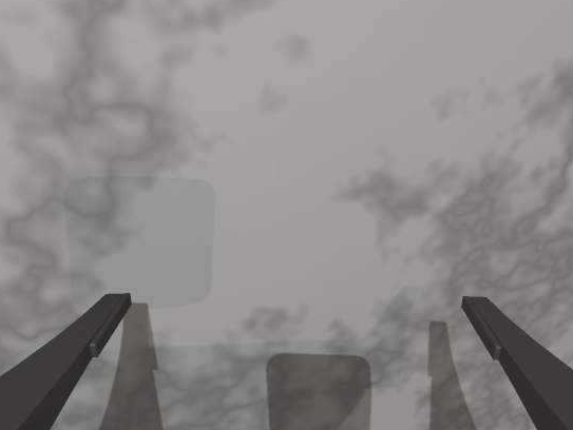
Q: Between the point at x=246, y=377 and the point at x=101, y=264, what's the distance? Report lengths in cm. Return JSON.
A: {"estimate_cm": 7.5}
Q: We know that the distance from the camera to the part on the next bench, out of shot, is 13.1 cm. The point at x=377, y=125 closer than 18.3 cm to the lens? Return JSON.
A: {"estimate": true}
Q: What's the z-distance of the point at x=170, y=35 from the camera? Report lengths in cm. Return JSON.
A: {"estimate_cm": 12.7}
